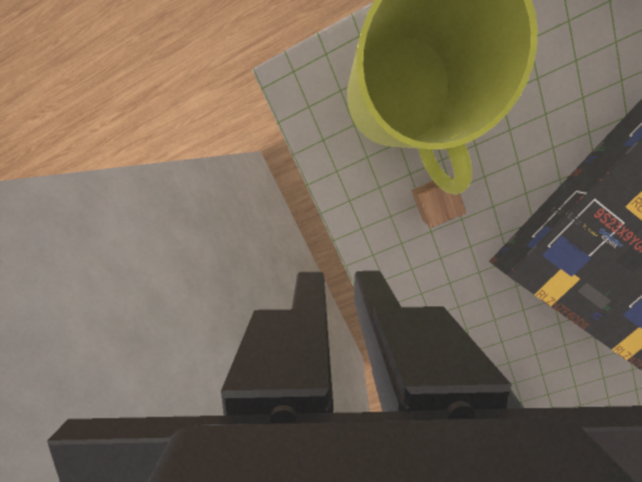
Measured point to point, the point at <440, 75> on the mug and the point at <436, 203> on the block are 100 mm apart.
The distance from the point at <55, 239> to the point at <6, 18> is 1388 mm.
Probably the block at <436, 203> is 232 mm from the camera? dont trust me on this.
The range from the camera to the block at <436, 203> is 245 mm.
